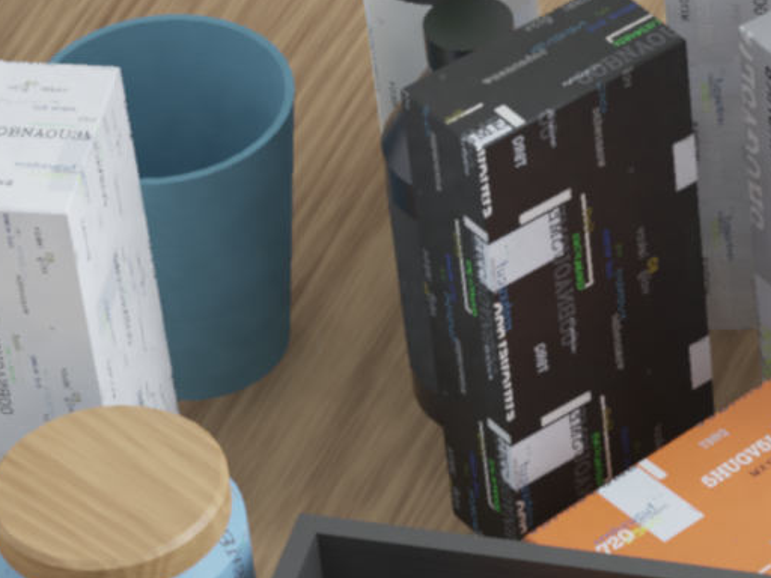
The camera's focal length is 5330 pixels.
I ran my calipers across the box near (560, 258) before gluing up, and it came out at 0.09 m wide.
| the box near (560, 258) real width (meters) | 0.09 |
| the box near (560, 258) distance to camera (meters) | 1.68 |
